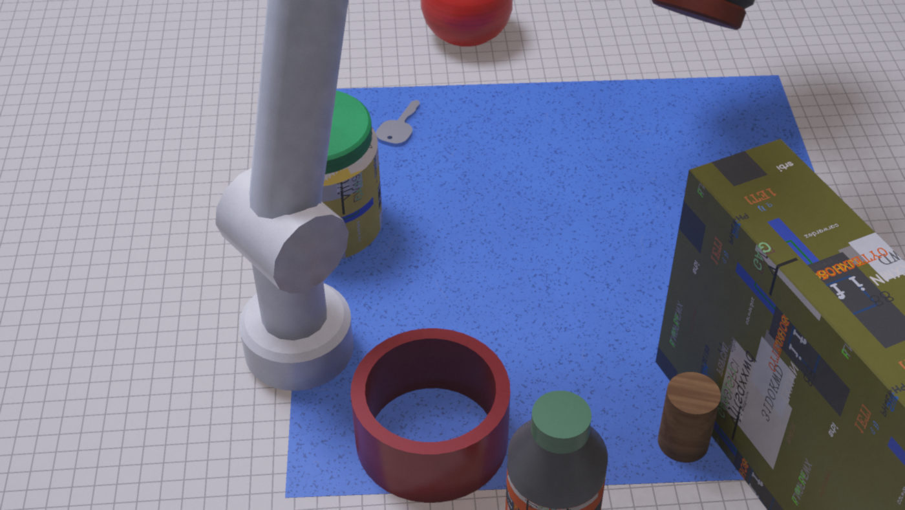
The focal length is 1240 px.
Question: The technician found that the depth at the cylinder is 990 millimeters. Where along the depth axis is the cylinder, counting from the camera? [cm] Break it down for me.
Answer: Depth ~ 99.0 cm (as stated)
So the depth is 99.0 cm.
